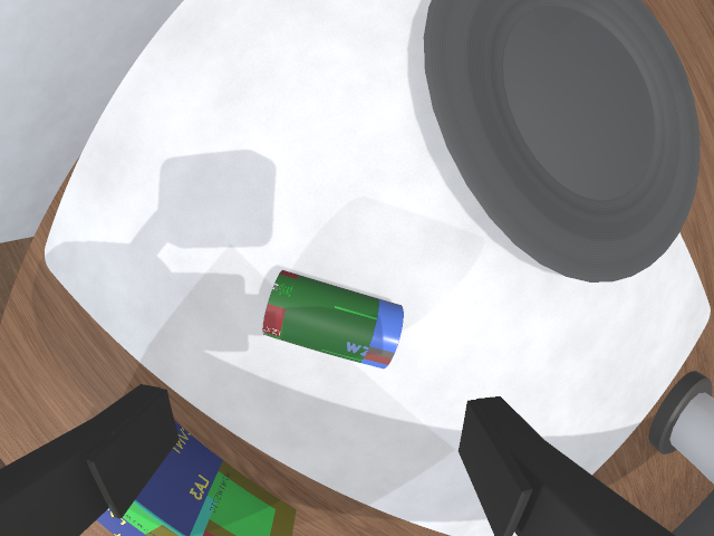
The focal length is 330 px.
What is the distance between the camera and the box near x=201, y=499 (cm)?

15.7 centimeters, roughly.

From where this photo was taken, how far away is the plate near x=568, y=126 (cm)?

The depth is 15.3 centimeters.

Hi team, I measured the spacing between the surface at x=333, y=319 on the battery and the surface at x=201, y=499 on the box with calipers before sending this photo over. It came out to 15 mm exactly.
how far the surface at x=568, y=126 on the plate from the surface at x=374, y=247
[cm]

They're about 13.4 centimeters apart.

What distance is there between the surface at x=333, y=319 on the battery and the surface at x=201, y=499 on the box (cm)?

Roughly 15 centimeters. The 15 mm figure must have the wrong number or unit.

